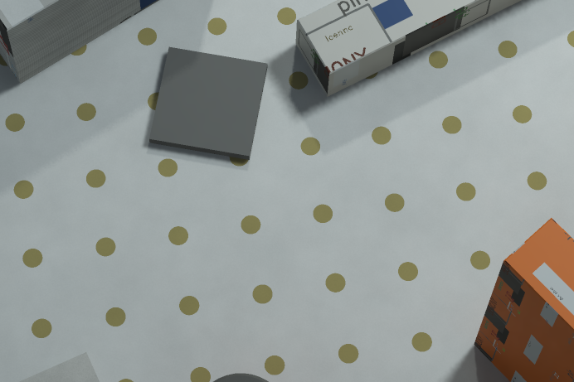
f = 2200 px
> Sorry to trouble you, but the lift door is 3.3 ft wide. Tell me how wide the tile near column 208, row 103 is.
~0.2 ft.
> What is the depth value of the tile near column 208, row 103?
~4.8 ft.
